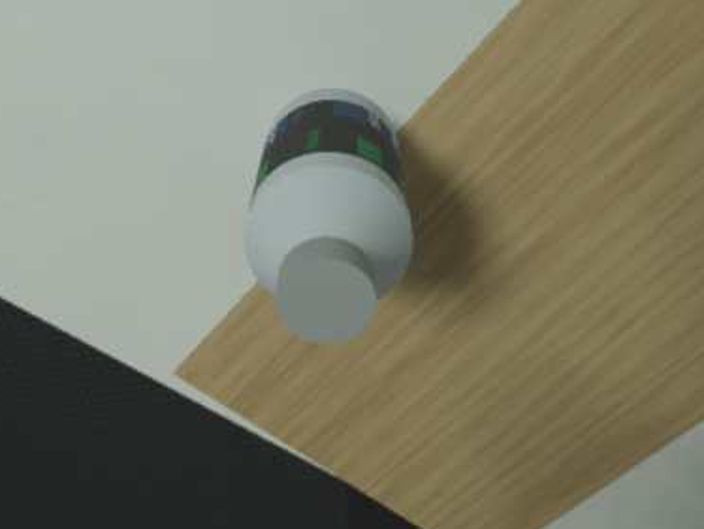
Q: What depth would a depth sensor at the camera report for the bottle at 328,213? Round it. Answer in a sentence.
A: Seen from the camera, the bottle at 328,213 lies at a depth of 23cm.
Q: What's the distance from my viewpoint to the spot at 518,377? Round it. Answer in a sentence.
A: The spot at 518,377 has a depth from the camera of 38cm.
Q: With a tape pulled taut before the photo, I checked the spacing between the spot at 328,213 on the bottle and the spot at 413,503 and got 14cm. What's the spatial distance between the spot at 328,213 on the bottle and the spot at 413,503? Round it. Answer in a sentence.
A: The 3D distance between the spot at 328,213 on the bottle and the spot at 413,503 comes to 14cm.
